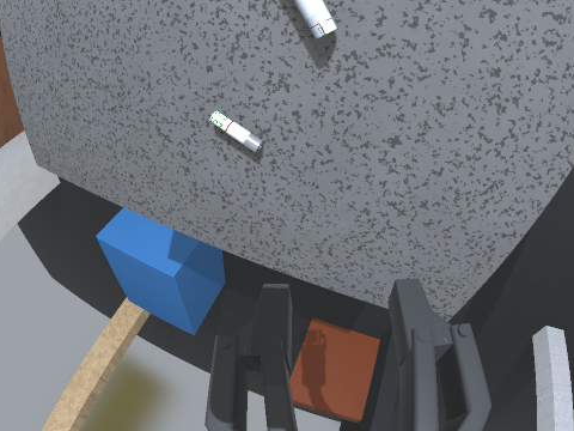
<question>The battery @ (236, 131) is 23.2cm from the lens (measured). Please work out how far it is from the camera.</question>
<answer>23.2cm.</answer>
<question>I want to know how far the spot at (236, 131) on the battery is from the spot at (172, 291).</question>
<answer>137.8cm.</answer>
